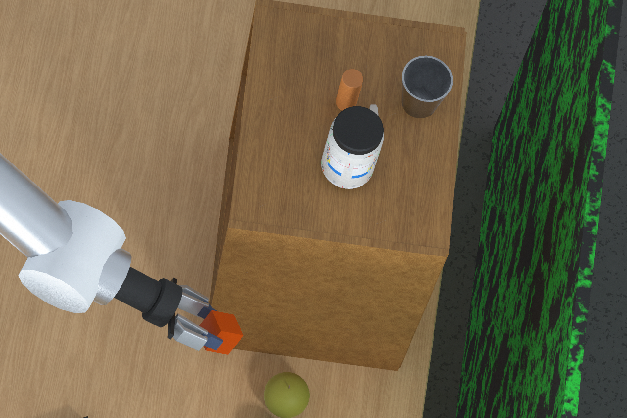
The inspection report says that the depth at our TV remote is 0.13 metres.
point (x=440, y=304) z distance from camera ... 4.71 metres.
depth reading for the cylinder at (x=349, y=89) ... 3.44 metres.
